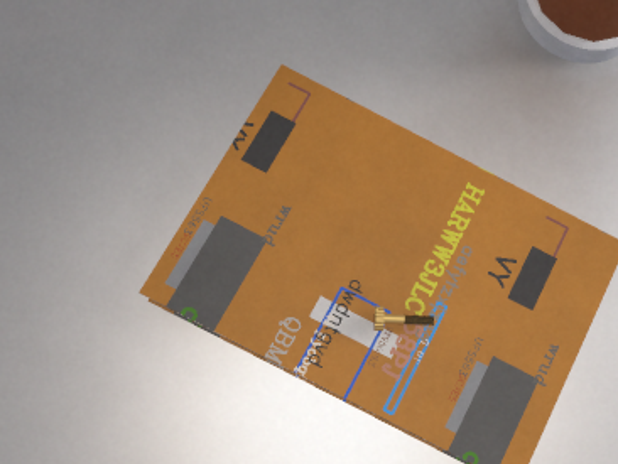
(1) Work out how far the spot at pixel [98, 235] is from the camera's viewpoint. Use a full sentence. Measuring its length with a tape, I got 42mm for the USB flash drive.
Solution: The spot at pixel [98, 235] has a depth from the camera of 477mm.
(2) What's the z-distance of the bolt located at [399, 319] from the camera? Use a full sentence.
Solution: The camera sees the bolt located at [399, 319] at a depth of 424mm.
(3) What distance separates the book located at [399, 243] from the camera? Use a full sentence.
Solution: Measured from the camera, the book located at [399, 243] is 448mm away.
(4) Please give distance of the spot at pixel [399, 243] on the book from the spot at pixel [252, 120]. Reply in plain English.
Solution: Straight-line distance, the spot at pixel [399, 243] on the book to the spot at pixel [252, 120]: 116mm.
